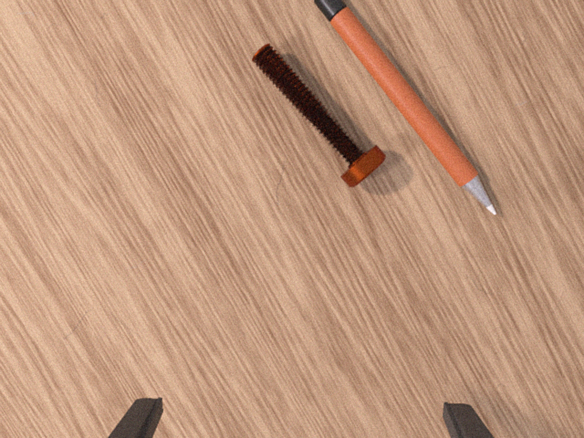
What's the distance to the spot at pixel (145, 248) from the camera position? 27.7 cm
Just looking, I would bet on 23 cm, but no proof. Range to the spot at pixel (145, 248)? 27.7 cm
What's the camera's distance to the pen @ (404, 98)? 24.3 cm
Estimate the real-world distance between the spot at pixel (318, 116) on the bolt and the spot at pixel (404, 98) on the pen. 4.1 cm
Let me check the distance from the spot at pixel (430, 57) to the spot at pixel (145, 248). 17.3 cm
